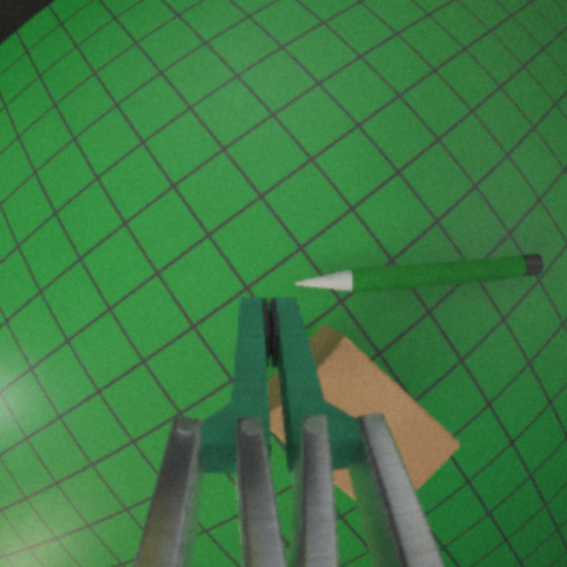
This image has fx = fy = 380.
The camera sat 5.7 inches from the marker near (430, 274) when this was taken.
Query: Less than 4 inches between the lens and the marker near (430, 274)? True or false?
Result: False
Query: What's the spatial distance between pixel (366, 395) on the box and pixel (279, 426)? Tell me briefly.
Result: Straight line: 1 inch.
